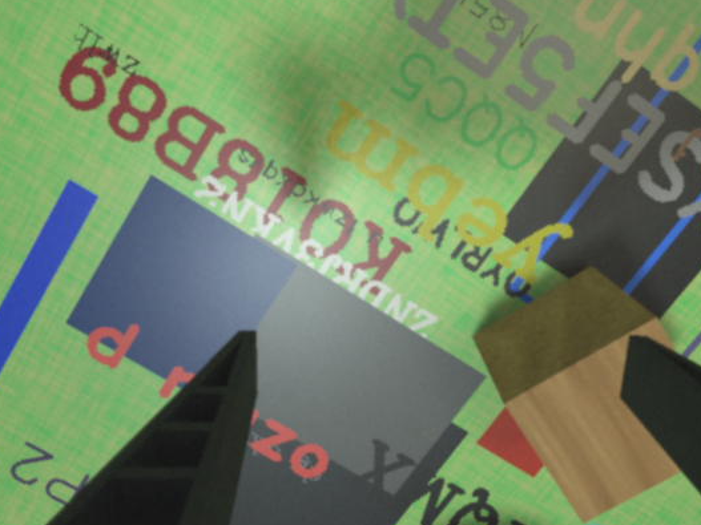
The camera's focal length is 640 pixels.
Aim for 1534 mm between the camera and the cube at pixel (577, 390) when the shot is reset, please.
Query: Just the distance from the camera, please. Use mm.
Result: The camera is 164 mm from the cube at pixel (577, 390).
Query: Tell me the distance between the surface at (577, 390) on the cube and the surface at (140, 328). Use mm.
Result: Just about 132 mm.
